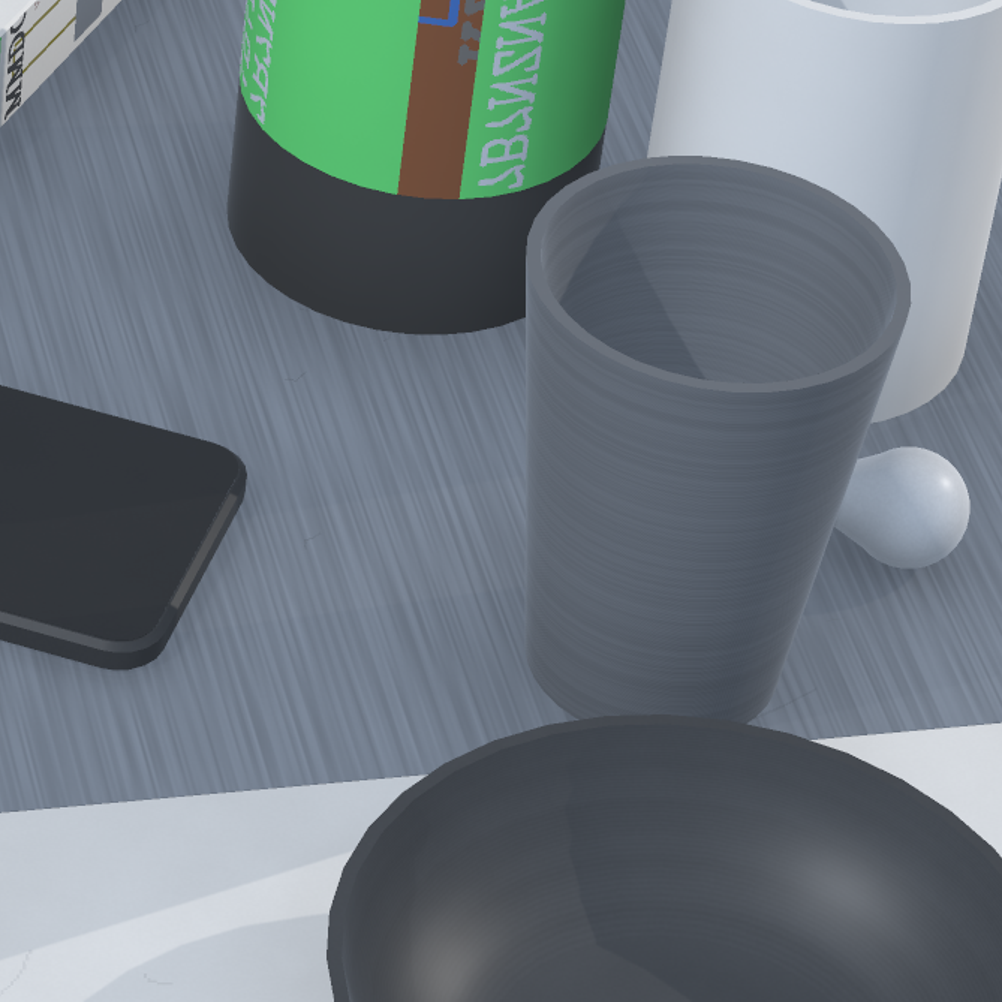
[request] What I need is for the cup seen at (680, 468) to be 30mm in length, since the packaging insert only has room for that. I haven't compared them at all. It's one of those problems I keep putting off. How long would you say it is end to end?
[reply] Around 121mm
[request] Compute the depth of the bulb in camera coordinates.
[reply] Around 1136mm
